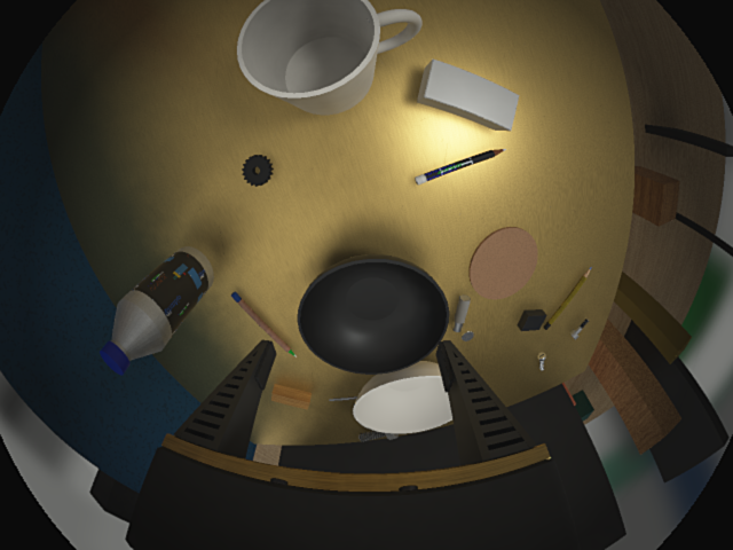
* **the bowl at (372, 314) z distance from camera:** 12 in
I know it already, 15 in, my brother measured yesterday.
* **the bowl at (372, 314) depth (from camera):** 15 in
